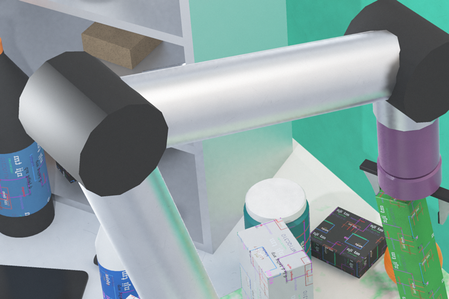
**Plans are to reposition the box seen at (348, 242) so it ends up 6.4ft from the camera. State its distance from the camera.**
7.1ft

